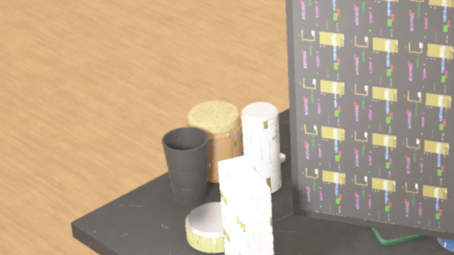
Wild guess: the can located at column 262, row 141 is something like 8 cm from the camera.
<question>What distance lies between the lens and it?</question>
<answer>178 cm</answer>
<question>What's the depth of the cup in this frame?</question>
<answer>177 cm</answer>
